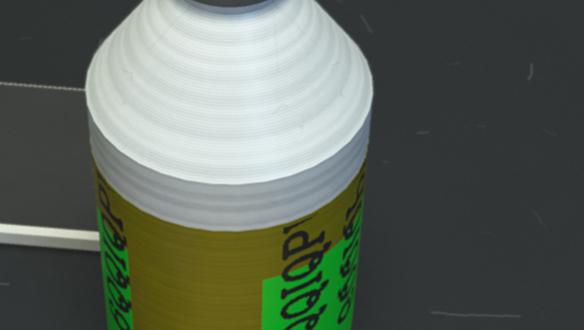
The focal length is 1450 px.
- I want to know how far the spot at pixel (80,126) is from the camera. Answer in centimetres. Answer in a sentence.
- Its depth is about 48.8cm.
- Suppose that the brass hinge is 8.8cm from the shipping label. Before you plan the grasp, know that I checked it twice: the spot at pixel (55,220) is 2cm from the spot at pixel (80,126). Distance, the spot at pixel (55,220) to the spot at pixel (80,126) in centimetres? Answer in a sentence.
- It comes to 2cm.
